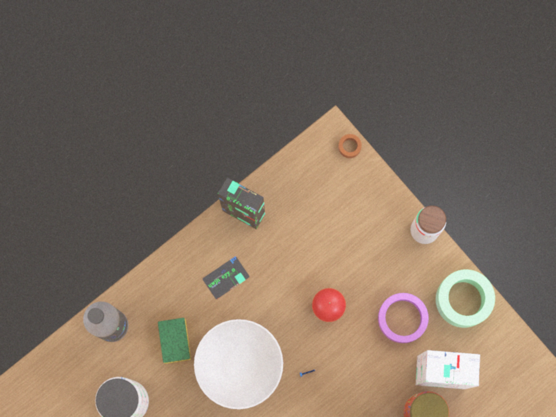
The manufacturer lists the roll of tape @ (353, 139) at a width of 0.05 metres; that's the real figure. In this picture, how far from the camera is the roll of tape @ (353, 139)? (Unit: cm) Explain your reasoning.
Actual size ~ 5.0 cm (from the question)
Edges: (338, 146), (361, 146)
Size in pixels = 361 - 338 = 23 px
Focal length ~ 1130 px
Depth = focal length * actual size / size in pixels = 1130 * 5.0 / 23 = 245.7 cm
